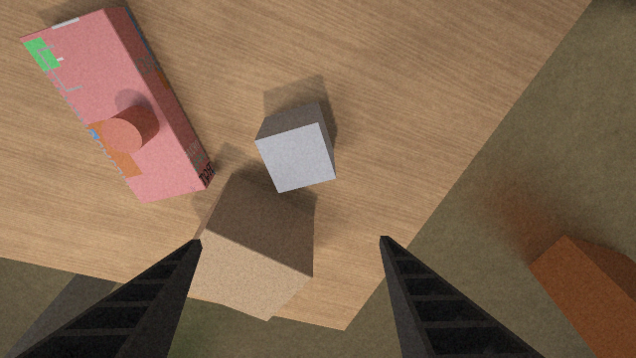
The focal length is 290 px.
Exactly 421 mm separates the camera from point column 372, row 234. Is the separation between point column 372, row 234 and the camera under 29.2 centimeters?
no
